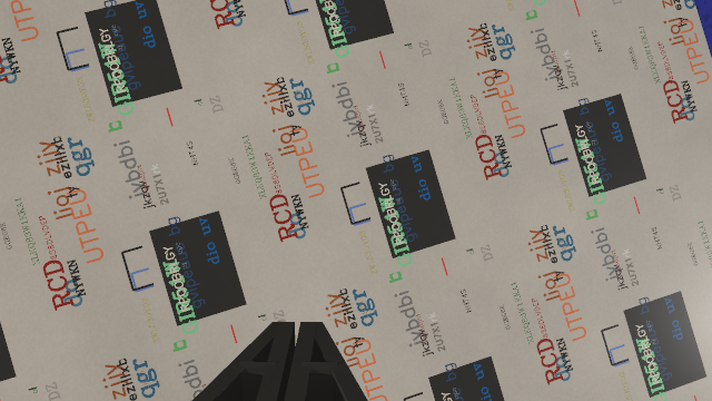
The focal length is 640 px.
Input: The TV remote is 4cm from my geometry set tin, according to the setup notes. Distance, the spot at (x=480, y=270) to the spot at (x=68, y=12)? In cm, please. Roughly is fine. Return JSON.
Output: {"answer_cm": 15}
